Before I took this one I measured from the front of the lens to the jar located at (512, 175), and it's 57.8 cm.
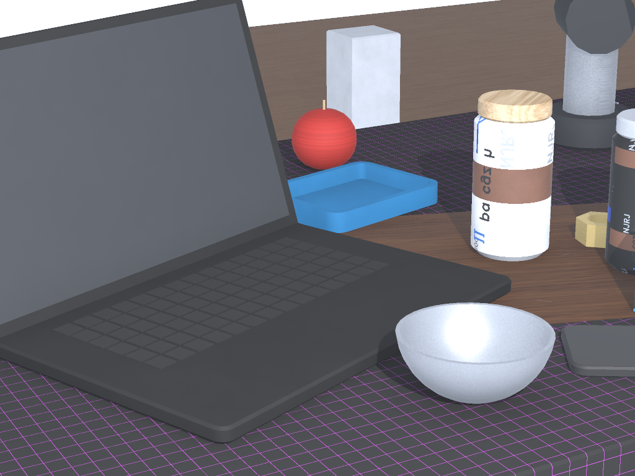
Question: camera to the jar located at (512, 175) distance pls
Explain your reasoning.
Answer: Distance from the camera = 57.8 cm (from the question)
No estimate is needed, so the answer is 57.8 cm.
